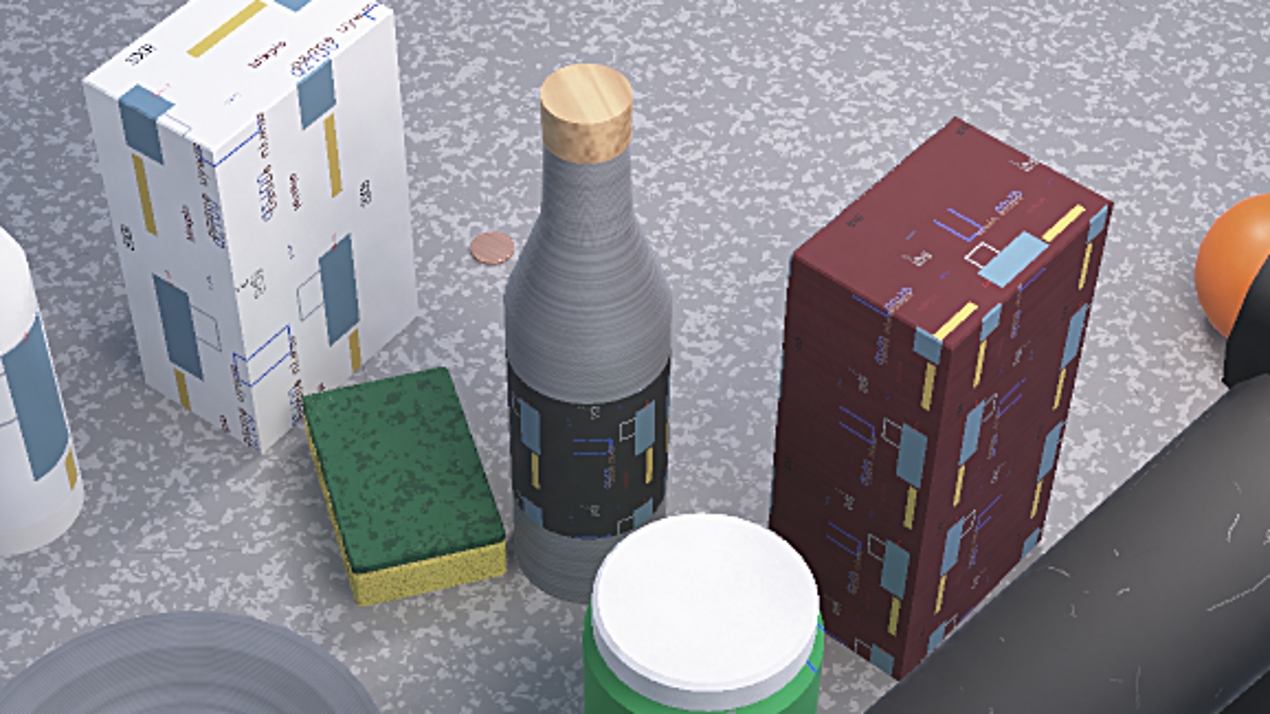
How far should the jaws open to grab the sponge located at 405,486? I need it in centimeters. 6.2 cm
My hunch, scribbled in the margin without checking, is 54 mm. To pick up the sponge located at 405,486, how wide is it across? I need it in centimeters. 6.2 cm
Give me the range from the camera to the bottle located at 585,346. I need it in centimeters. 85.8 cm
